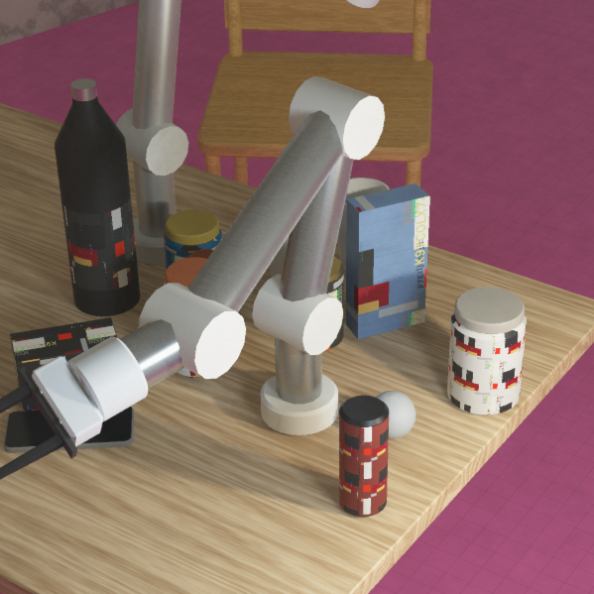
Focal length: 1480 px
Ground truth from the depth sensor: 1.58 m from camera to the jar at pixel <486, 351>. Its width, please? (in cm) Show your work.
Depth = 158.0 cm (your figure)
Edge pixels: (449, 347), (522, 354)
Size in the image = sqrt((522 - 449)^2 + (354 - 347)^2) = 73 px
Actual size = depth * size in the image / focal length = 158.0 * 73 / 1480 = 7.8 cm
